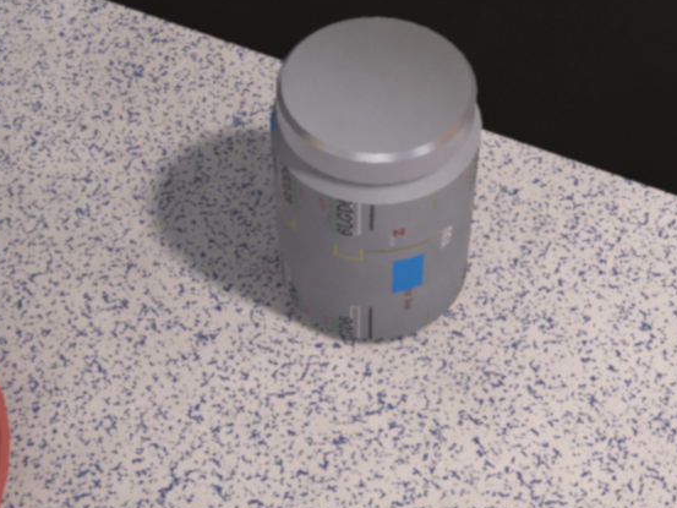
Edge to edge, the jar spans 7.1 centimeters.
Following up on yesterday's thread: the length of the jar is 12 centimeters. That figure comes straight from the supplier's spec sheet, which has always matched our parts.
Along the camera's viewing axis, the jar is 44.7 centimeters out.
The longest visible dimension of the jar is 12 centimeters.
